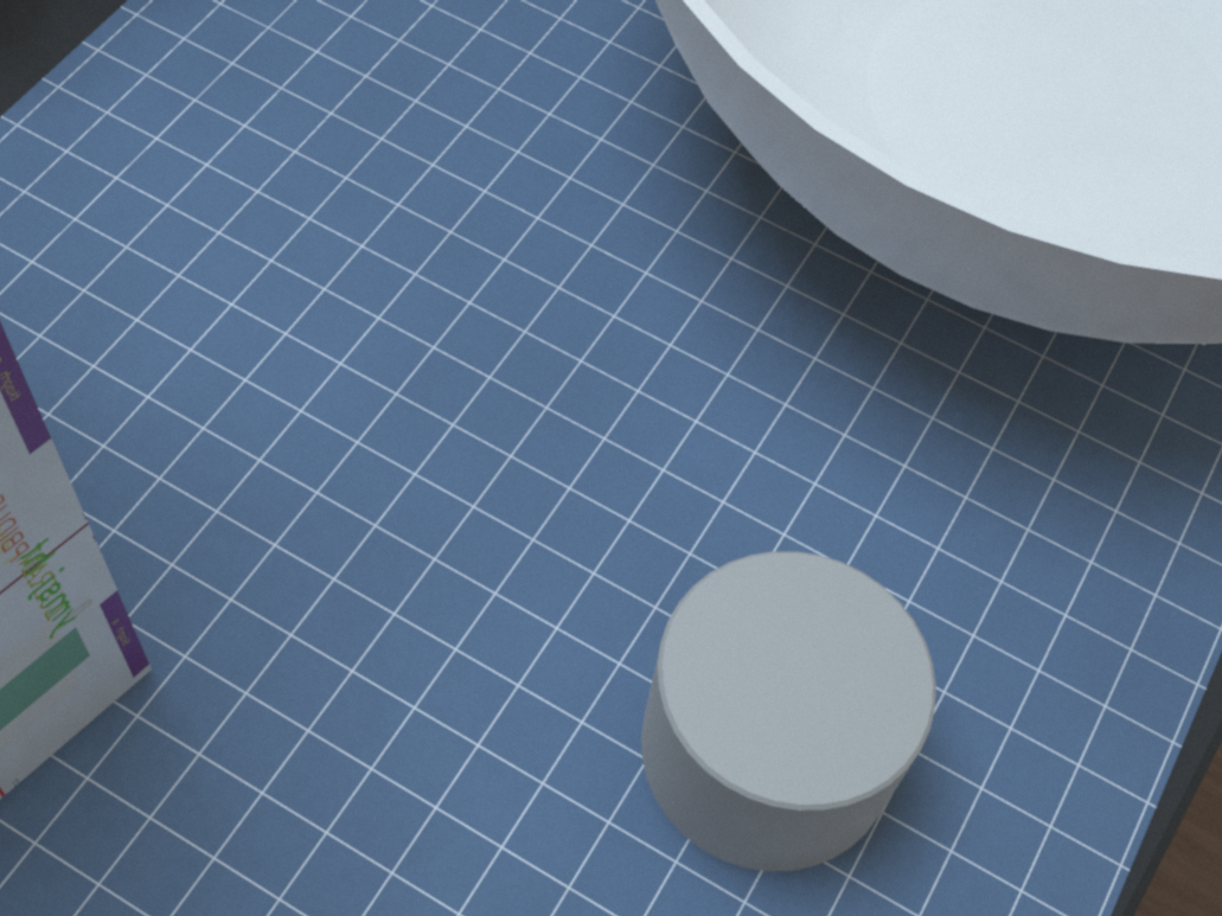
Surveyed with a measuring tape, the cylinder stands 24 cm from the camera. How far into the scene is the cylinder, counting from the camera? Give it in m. 0.24 metres.
